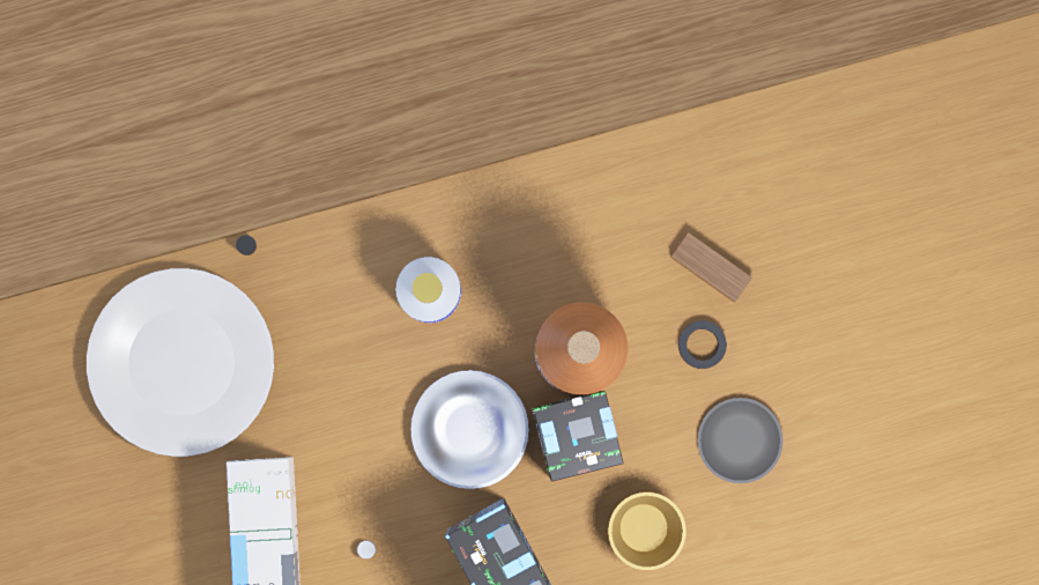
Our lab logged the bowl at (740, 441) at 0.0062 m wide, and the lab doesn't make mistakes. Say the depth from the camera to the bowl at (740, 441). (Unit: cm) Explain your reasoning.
0.0062 m can't be right, so I'll go by the picture.
Real size ~ 8.4 cm
Edge pixels: (698, 440), (781, 440)
Size in the image = 781 - 698 = 83 px
Focal length ~ 3790 px
Distance from the camera = focal length * real size / size in the image = 3790 * 8.4 / 83 = 383.6 cm
